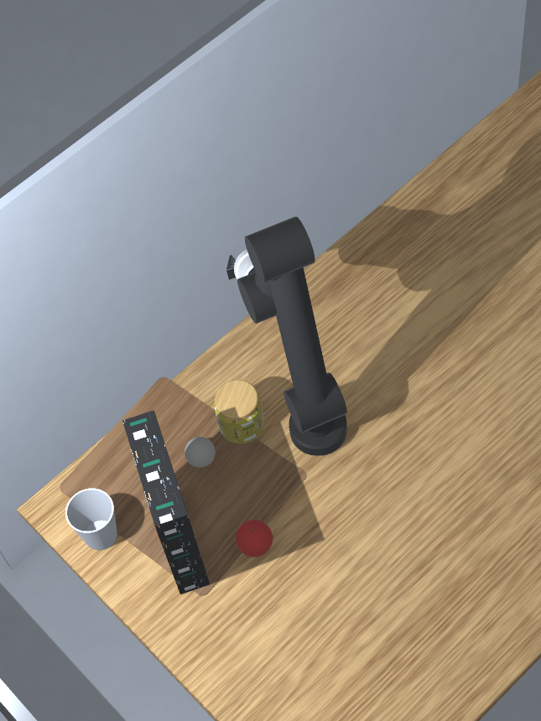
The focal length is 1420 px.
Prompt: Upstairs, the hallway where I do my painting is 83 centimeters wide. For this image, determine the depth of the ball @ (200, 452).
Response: 260 centimeters

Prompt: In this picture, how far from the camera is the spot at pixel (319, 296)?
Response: 281 centimeters

